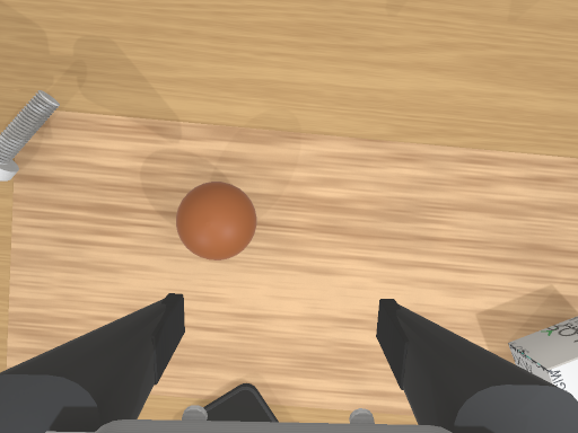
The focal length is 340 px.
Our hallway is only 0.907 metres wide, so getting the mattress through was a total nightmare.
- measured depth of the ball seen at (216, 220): 0.215 metres
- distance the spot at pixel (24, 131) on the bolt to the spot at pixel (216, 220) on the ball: 0.164 metres
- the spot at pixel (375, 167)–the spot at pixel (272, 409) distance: 0.219 metres
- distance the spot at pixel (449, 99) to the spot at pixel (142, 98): 0.244 metres
